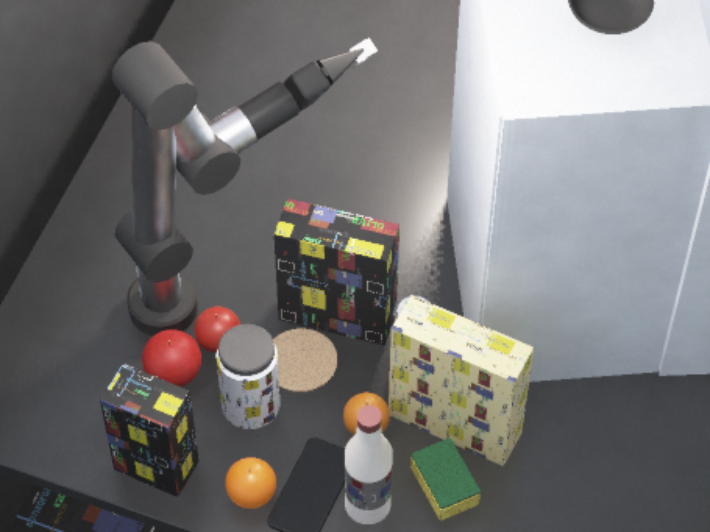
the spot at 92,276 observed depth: 283 cm
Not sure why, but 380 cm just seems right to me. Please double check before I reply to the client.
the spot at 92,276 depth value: 283 cm
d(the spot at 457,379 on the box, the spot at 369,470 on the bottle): 16 cm
